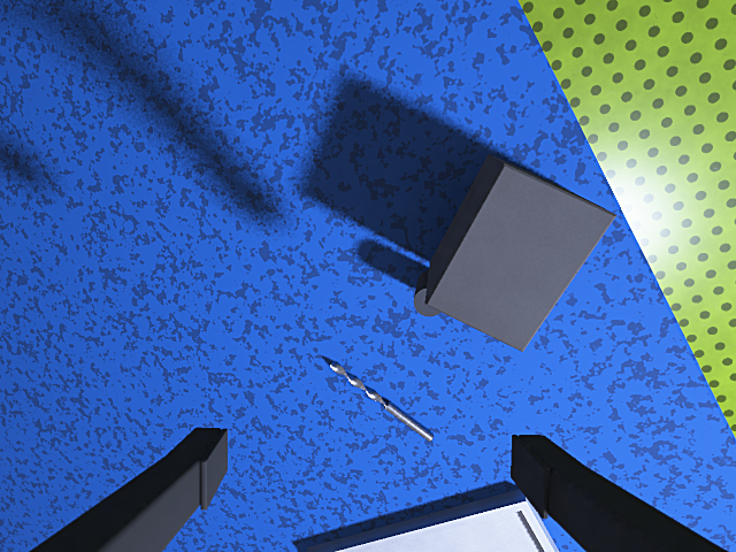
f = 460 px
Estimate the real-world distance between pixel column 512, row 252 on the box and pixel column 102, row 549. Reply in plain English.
Approximately 153 mm.
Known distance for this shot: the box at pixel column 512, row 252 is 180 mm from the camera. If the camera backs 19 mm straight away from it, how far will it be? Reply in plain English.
That would be 199 mm.
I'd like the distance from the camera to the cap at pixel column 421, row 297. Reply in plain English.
227 mm from the camera.
